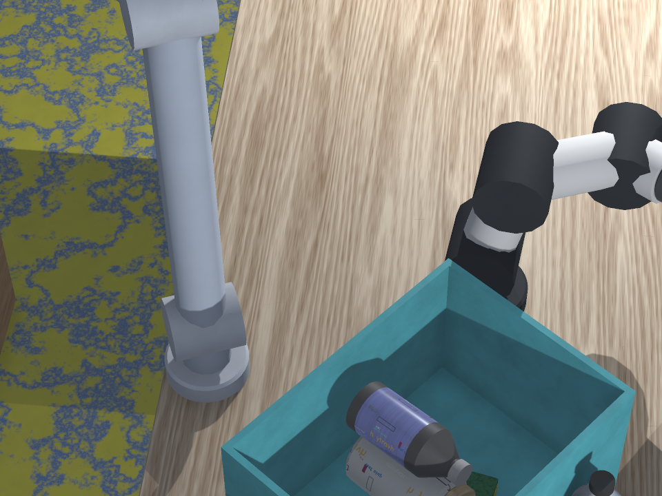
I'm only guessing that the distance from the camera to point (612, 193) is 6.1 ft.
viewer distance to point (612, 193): 7.7 ft.
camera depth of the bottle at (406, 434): 6.8 ft.
